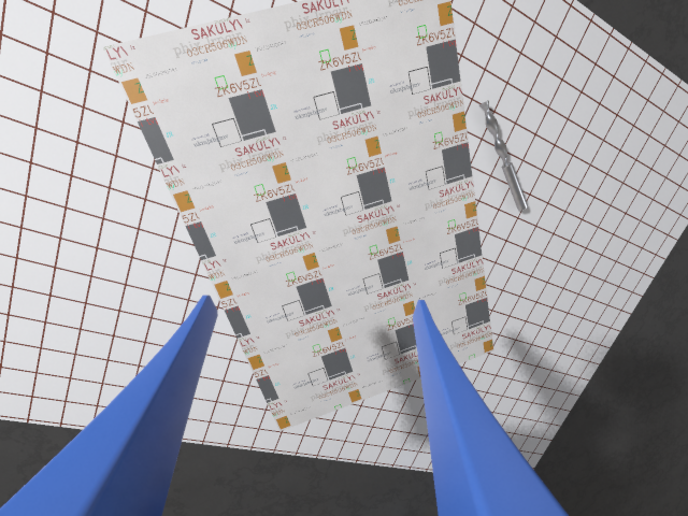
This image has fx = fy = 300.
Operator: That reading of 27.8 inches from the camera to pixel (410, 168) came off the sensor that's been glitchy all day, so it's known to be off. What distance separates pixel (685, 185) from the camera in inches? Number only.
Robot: 10.6
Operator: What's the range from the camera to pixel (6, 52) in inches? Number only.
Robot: 6.2
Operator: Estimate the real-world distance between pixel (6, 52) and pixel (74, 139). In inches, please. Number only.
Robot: 1.9
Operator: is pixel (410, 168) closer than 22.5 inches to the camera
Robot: Yes
